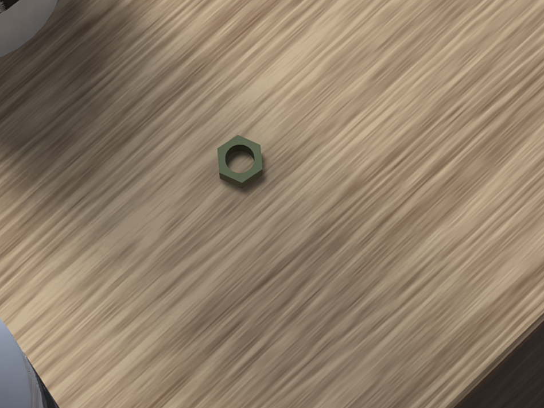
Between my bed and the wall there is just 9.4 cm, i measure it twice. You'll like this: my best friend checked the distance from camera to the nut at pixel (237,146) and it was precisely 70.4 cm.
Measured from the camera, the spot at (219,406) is 68.6 cm away.
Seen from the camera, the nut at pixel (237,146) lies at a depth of 70.4 cm.
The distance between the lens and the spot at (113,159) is 70.9 cm.
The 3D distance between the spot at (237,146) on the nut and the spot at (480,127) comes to 8.9 cm.
